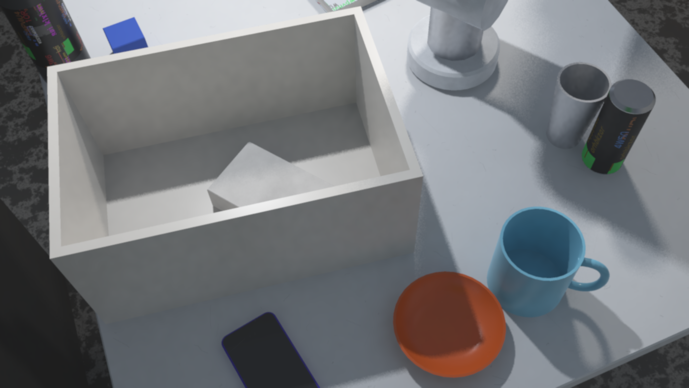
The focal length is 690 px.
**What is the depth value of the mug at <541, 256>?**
The camera depth at the mug at <541, 256> is 33.2 inches.

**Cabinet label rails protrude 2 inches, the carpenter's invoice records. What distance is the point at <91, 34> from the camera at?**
The z-distance from the camera to the point at <91, 34> is 42.4 inches.

